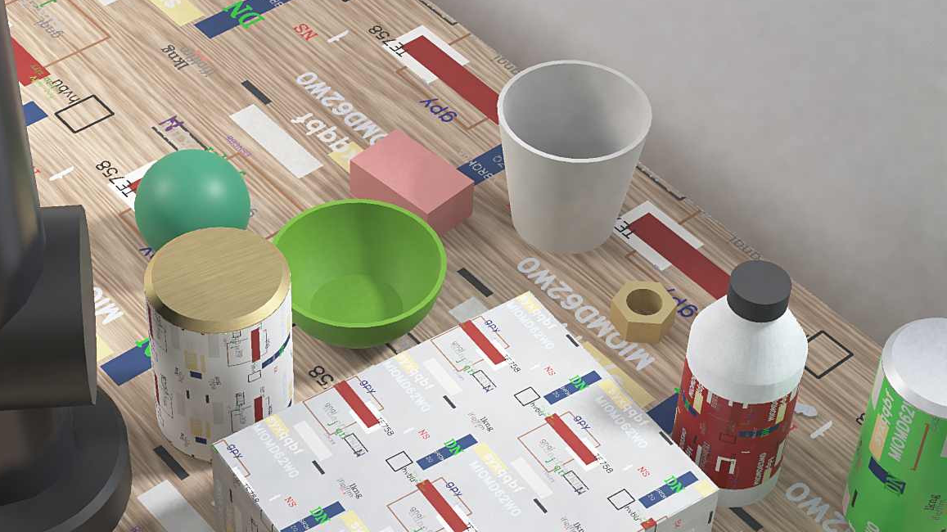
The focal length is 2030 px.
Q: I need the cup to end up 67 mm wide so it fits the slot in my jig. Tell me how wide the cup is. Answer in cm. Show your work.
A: Distance from the camera: about 115.2 cm
Endpoints: (505, 165), (642, 147)
Apparent span = sqrt((642 - 505)^2 + (165 - 147)^2) = 138 px
Physical span = distance from the camera * apparent span / focal length = 115.2 * 138 / 2030 = 7.8 cm
